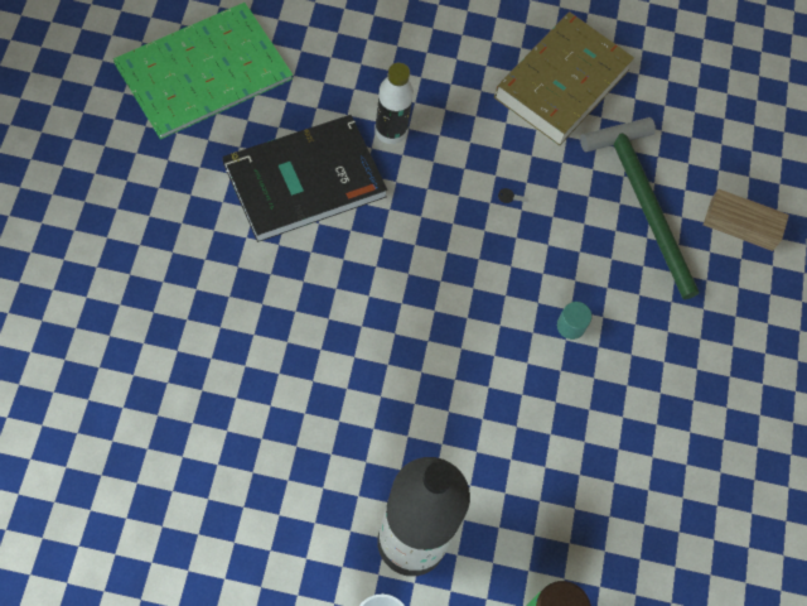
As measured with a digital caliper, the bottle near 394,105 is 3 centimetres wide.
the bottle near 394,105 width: 3 centimetres
